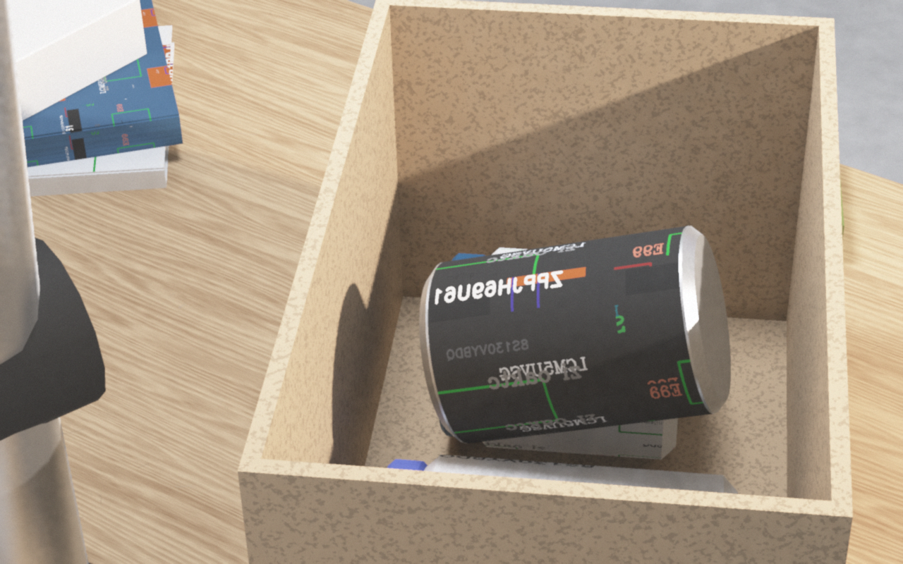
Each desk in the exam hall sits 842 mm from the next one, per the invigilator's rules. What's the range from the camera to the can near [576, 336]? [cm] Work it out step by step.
Actual size: about 7.3 cm
Opposite edges: (561, 244), (587, 428)
Size in the image = sqrt((587 - 561)^2 + (428 - 244)^2) = 186 px
Focal length: about 2020 px
Distance = focal length * actual size / size in the image = 2020 * 7.3 / 186 = 79.3 cm
